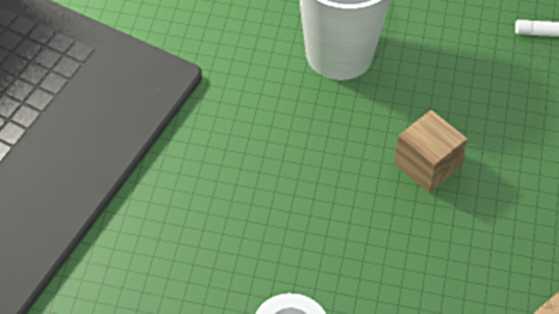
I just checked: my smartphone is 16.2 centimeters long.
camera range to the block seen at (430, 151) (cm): 101.5
